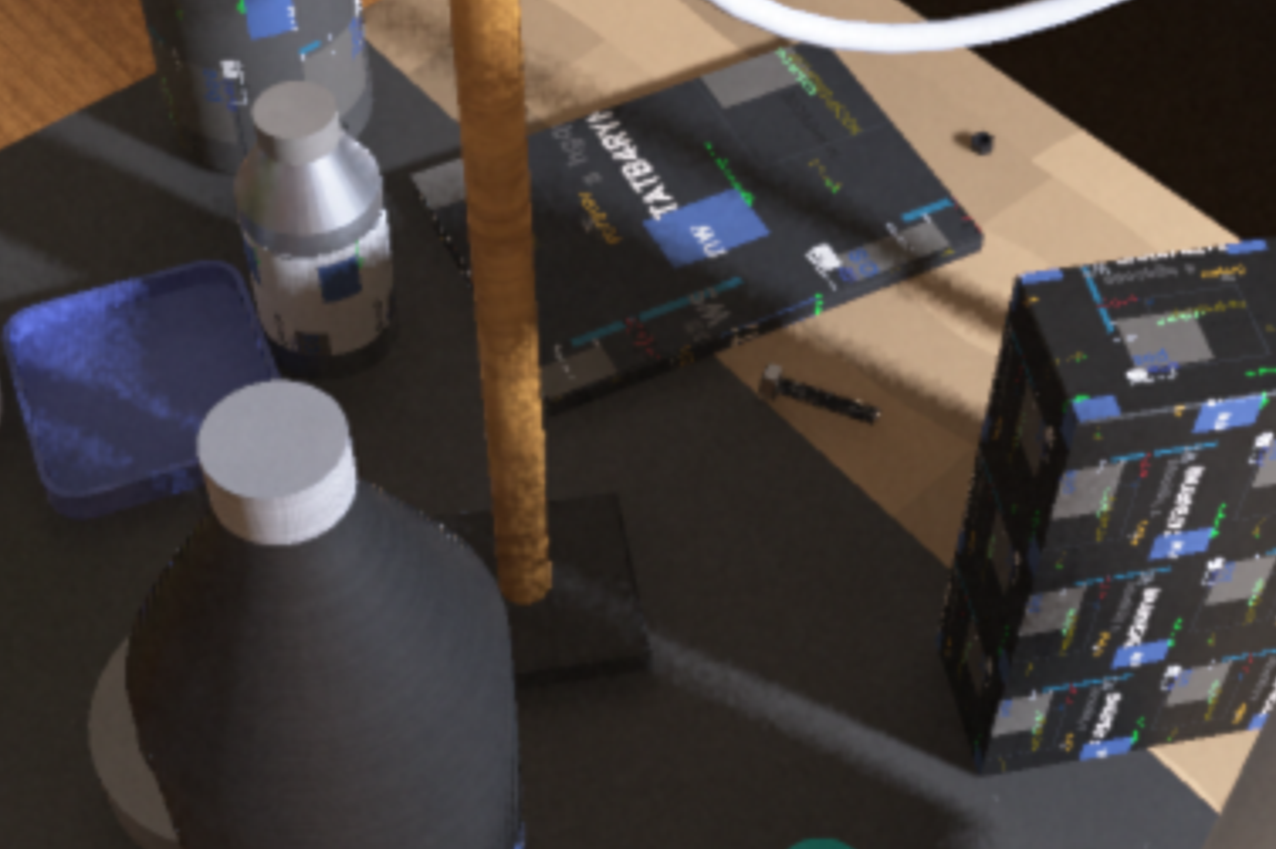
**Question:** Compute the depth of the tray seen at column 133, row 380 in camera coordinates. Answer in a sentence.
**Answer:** It's 828 mm away.

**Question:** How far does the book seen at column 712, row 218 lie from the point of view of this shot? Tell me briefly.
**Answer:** Roughly 876 mm.

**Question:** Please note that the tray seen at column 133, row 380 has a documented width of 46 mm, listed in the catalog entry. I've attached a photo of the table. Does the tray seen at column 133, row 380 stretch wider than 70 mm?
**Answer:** No.

